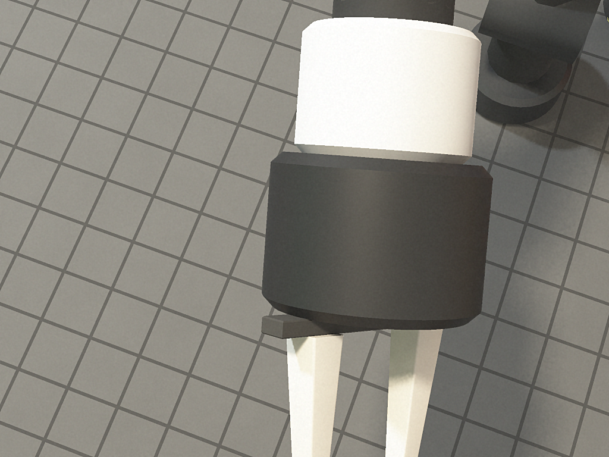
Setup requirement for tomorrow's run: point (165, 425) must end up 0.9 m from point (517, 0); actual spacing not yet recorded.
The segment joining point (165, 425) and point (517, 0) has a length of 0.334 m.
